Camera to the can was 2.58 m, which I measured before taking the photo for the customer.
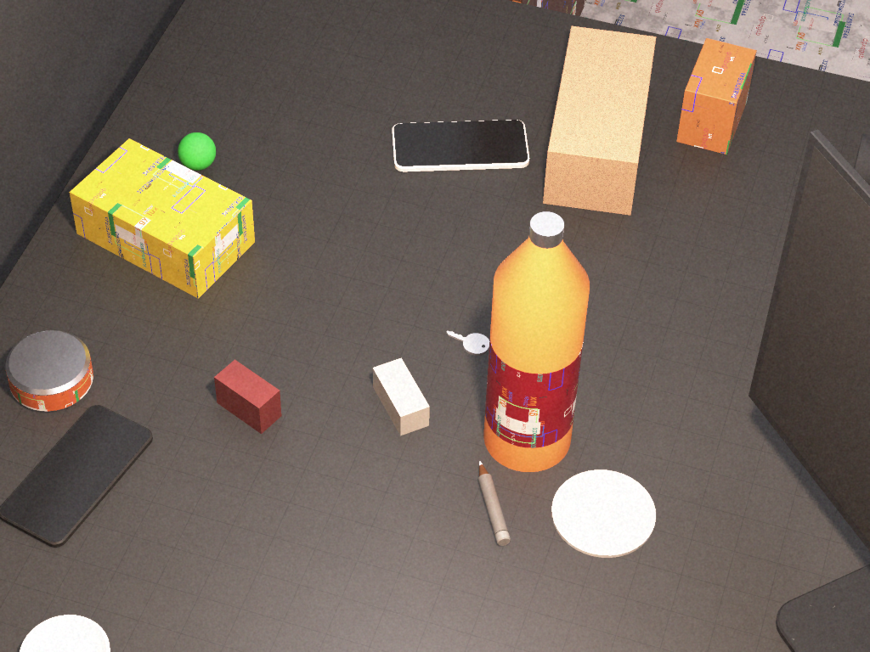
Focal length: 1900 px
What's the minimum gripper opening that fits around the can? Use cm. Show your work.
Depth ≈ 258.0 cm (from the question)
Edge pixels: (9, 381), (90, 360)
Size in pixels = √((90 − 9)² + (381 − 360)²) = 84 px
Physical size = depth × size in pixels / focal length = 258.0 × 84 / 1900 = 11.4 cm
